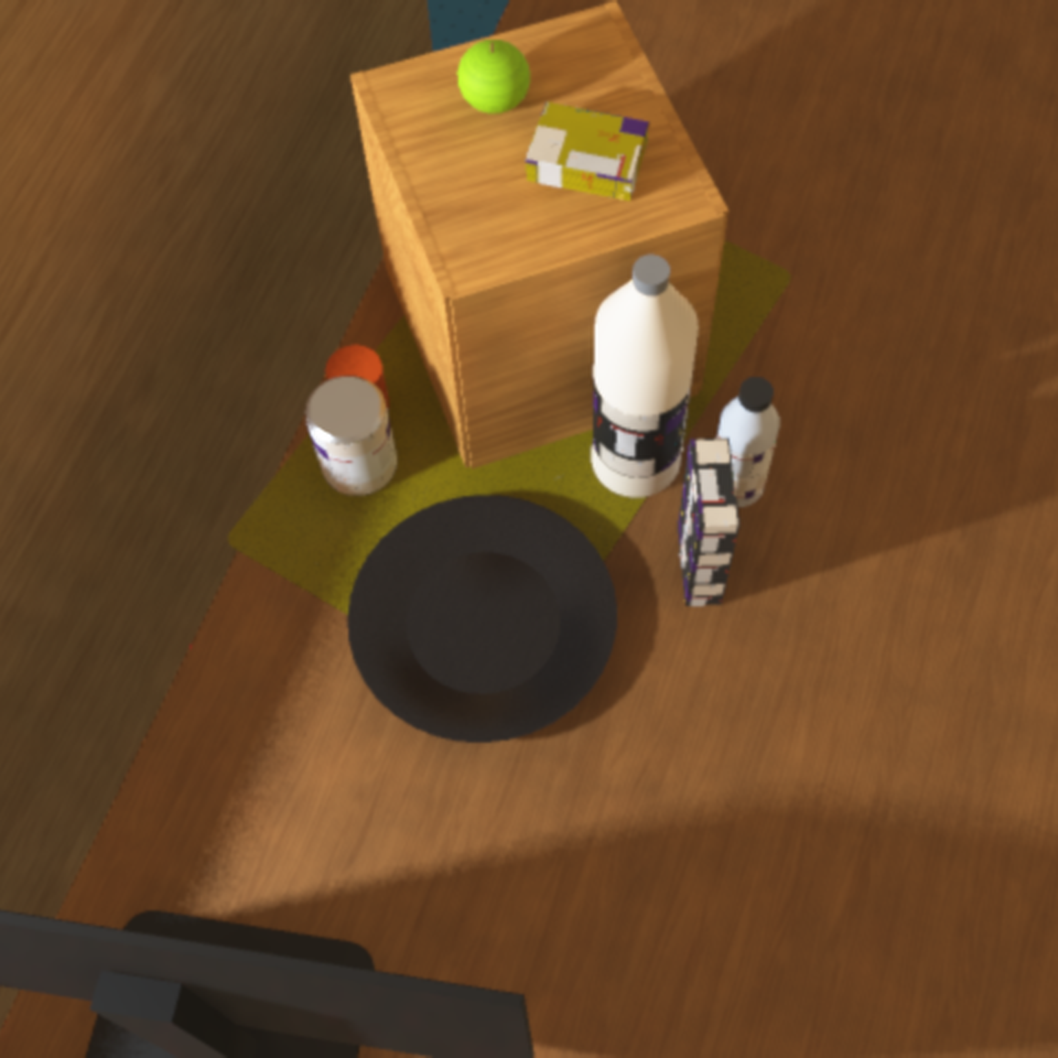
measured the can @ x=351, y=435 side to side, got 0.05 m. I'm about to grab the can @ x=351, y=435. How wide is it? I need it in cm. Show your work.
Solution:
Actual size = 5.0 cm (as stated)
There's nothing to calculate: the width is 5.0 cm.
